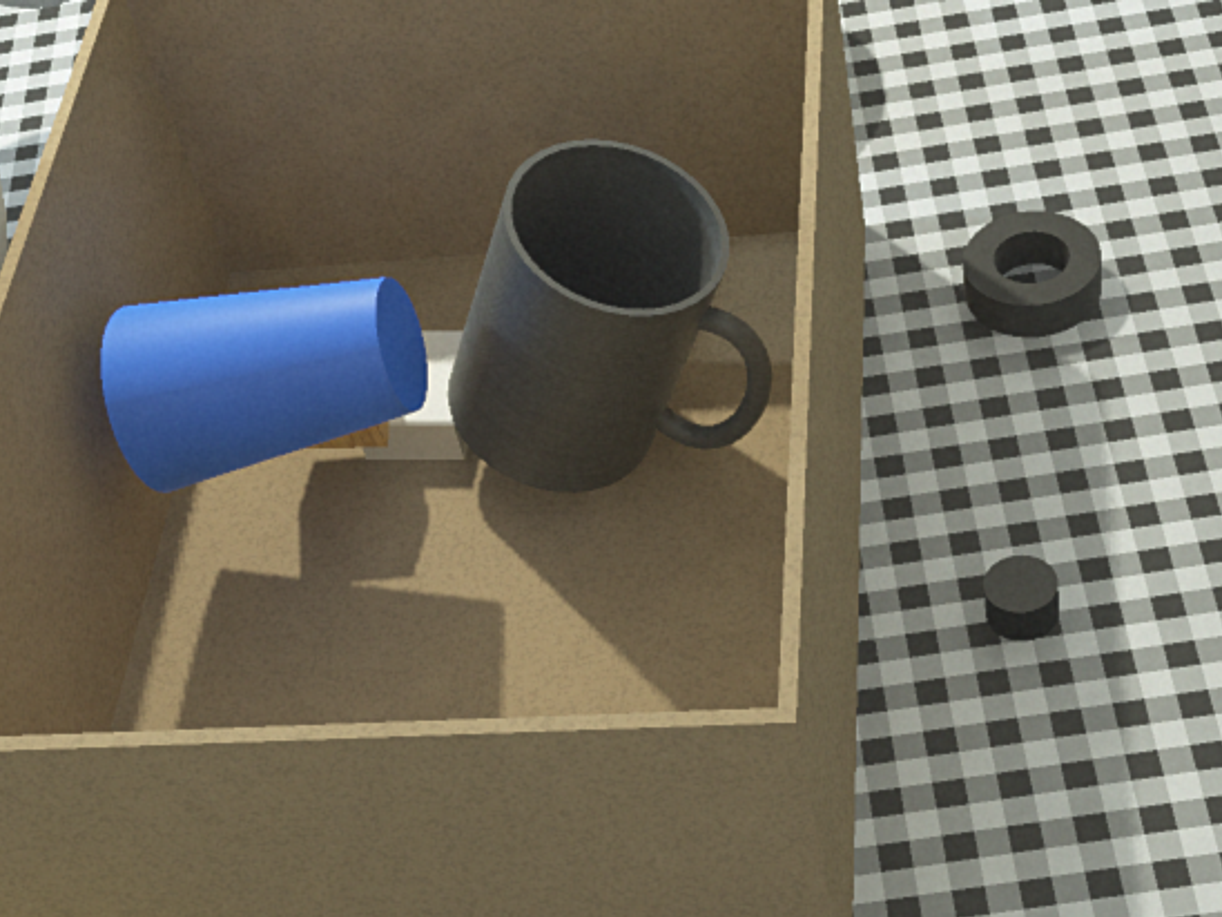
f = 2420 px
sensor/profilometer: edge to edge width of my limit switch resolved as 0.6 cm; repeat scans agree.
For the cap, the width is 2.7 cm.
